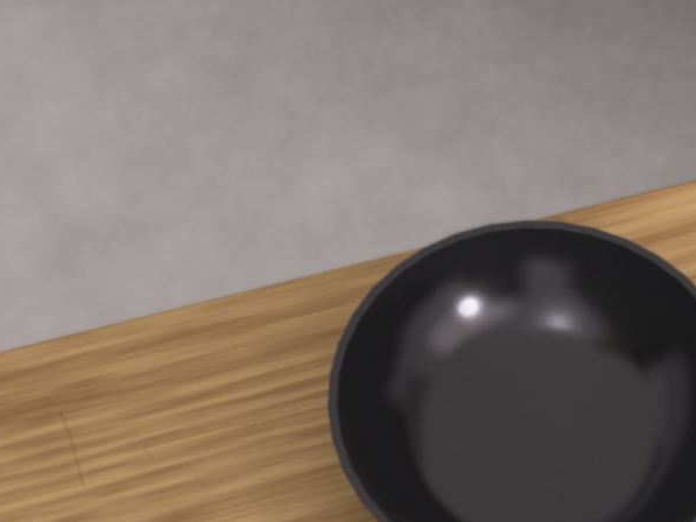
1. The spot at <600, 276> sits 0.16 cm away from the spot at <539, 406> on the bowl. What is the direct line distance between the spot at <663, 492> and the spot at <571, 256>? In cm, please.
around 8.6 cm
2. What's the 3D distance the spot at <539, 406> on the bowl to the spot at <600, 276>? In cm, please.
That 0.16 cm doesn't fit this picture. I'd estimate 4.8 cm.
